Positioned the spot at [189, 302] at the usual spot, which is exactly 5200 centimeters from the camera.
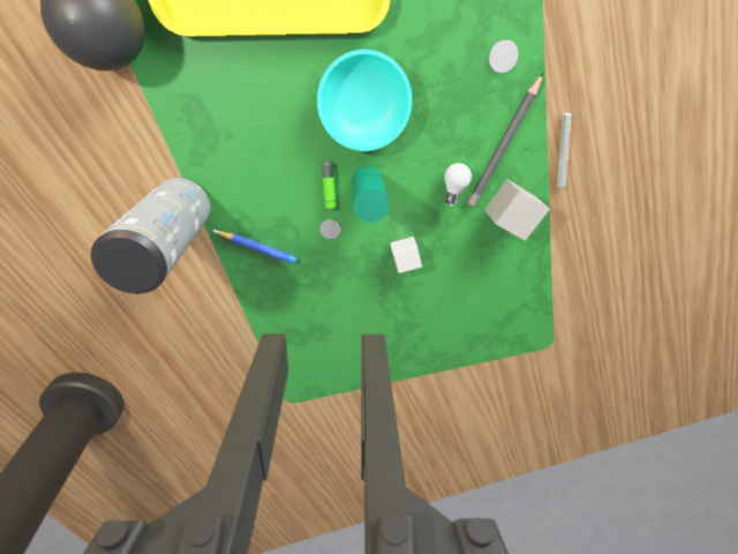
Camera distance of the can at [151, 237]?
31.9 centimeters.
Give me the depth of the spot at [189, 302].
I think there's been a mix-up: it looks like 49.4 centimeters, not 5200 centimeters.
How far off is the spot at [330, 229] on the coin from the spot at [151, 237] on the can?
18.2 centimeters.
